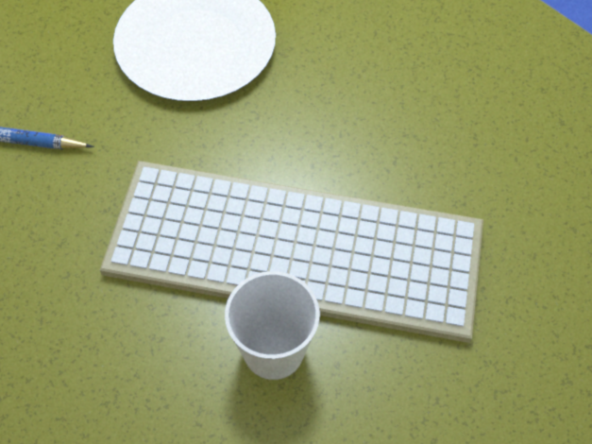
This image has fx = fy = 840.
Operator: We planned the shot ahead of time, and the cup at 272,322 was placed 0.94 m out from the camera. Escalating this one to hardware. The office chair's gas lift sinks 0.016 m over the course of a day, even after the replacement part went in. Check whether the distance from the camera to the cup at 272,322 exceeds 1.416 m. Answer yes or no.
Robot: No
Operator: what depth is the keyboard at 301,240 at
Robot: 0.98 m
